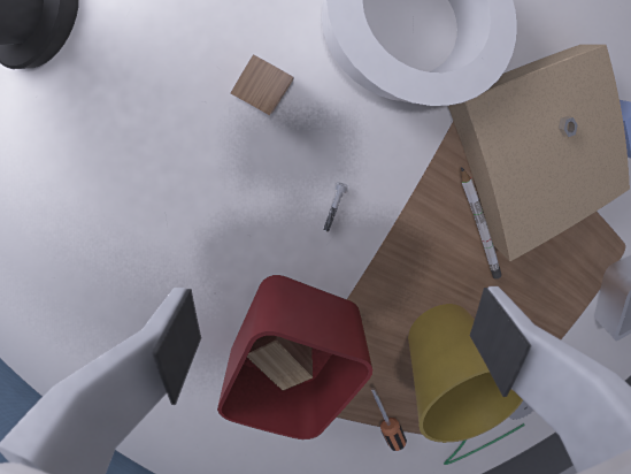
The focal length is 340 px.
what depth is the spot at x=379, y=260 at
around 26.7 centimetres

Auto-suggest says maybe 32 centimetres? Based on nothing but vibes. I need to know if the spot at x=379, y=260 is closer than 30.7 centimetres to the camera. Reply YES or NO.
YES

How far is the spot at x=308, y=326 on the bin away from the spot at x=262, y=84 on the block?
around 15.7 centimetres

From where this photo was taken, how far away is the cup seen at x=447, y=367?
around 21.6 centimetres

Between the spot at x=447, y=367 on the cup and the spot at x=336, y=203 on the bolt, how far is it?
around 14.1 centimetres

